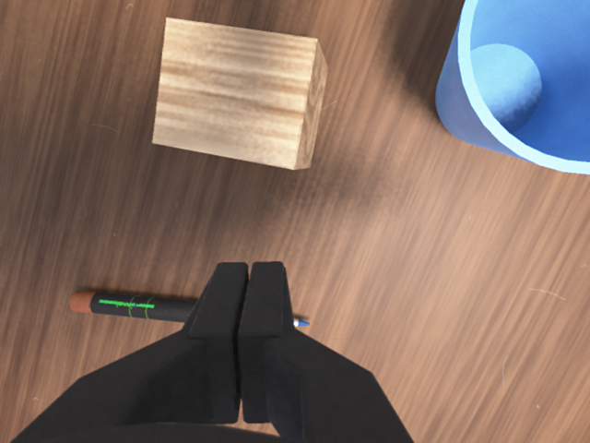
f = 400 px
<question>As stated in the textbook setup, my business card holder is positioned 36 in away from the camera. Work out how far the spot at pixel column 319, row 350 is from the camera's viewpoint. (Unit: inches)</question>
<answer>2.6</answer>
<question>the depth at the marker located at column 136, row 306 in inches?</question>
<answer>9.1</answer>
